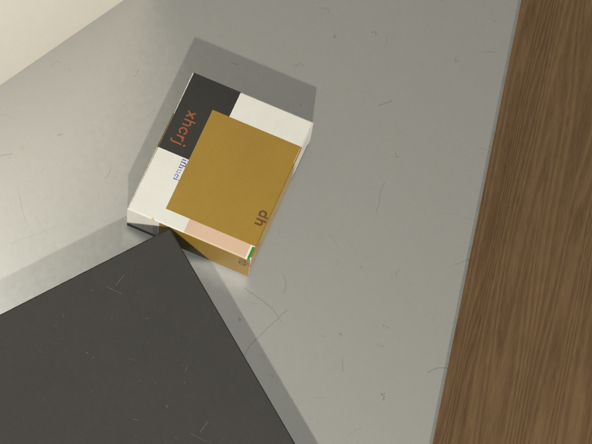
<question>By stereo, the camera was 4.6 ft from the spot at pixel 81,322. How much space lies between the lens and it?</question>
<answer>4.6 ft</answer>
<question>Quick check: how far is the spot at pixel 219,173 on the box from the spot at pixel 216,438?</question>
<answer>0.5 ft</answer>
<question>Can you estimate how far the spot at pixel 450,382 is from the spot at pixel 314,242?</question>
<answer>3.2 ft</answer>
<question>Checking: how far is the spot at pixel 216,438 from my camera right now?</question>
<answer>4.5 ft</answer>
